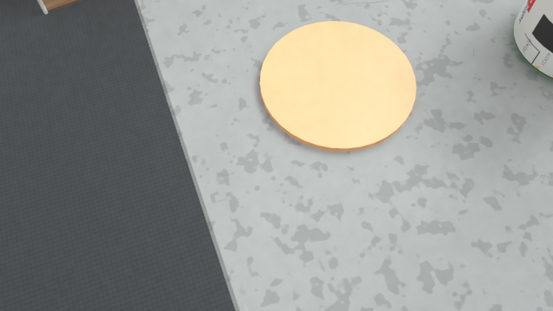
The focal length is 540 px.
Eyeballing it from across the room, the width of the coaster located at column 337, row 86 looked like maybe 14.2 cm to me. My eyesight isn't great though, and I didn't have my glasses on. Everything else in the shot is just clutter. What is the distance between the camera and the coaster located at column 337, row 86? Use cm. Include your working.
True size ≈ 9.8 cm
Edges: (260, 86), (415, 86)
Size in the image = 415 - 260 = 155 px
Distance = focal length × true size / size in the image = 540 × 9.8 / 155 = 34.1 cm
